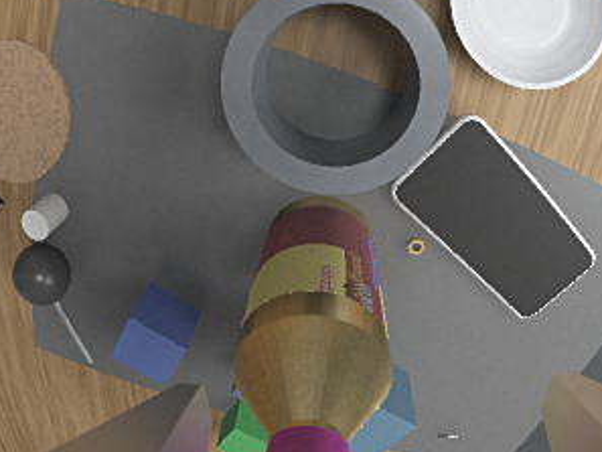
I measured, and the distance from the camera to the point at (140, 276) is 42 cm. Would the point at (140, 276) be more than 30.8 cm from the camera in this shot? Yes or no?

yes

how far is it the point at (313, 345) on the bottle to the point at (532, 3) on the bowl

27.9 cm

